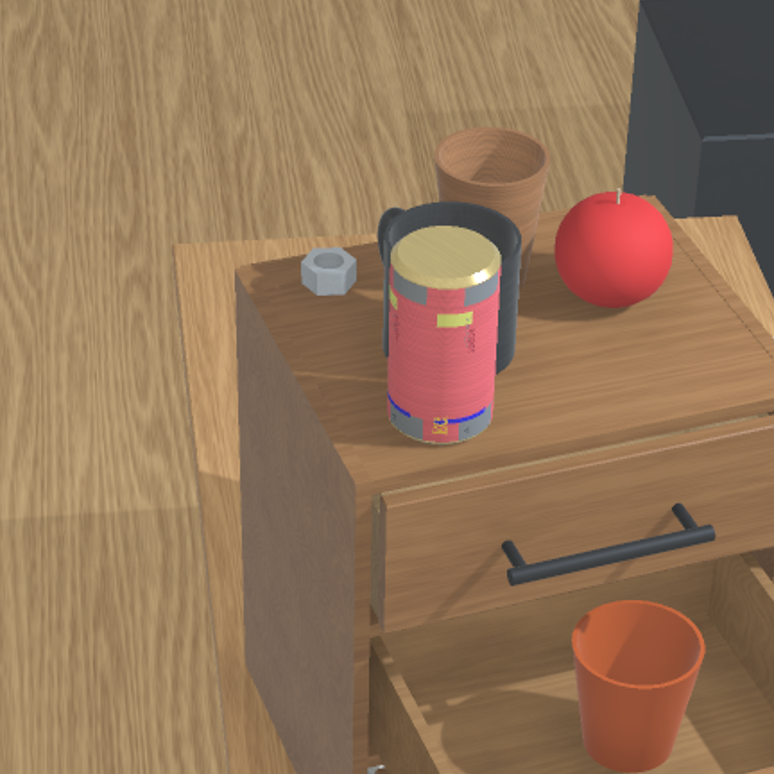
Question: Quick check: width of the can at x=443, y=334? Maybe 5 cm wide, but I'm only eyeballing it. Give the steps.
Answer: Distance from the camera ≈ 147.5 cm
Edges: (389, 332), (495, 337)
Apparent size = √((495 - 389)² + (337 - 332)²) = 106 px
Focal length ≈ 2460 px
Real size = distance from the camera · apparent size / focal length = 147.5 · 106 / 2460 = 6.4 cm
